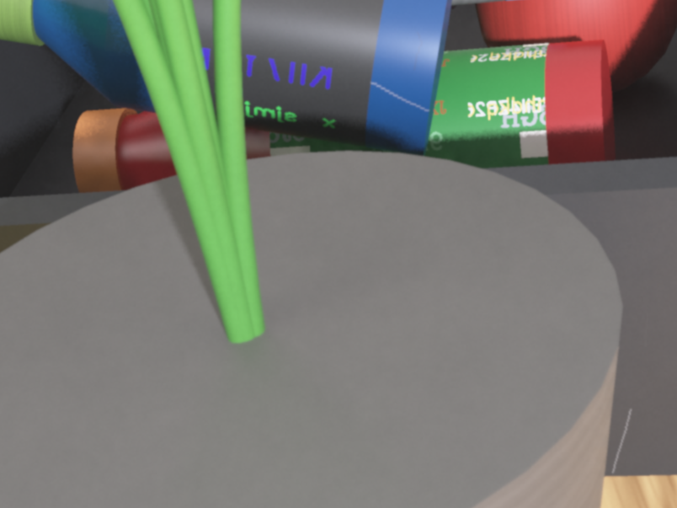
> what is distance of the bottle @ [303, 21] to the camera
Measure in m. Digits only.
0.407
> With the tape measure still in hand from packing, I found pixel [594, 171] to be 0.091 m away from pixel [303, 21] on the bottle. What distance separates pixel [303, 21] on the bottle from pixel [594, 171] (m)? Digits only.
0.091
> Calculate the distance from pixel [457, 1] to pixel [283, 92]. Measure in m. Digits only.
0.094
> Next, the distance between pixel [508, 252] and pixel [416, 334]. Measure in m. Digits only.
0.026
